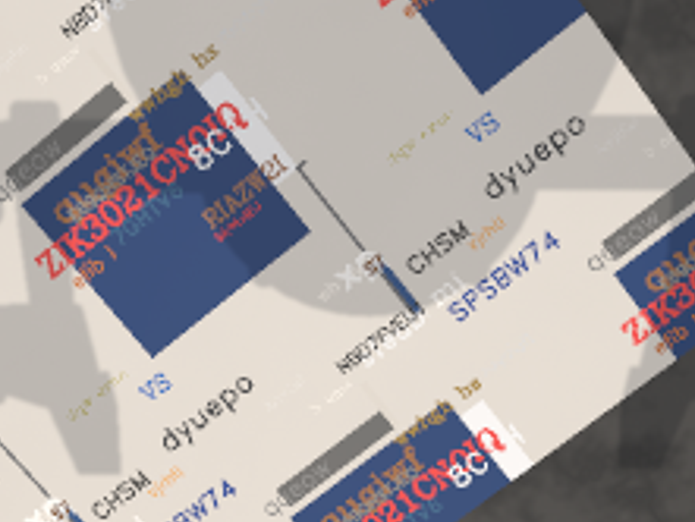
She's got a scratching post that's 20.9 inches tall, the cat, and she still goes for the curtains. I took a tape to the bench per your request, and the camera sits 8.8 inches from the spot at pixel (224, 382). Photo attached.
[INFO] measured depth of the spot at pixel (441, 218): 8.6 inches
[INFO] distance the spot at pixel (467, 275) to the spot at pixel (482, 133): 1.2 inches
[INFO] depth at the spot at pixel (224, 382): 8.8 inches
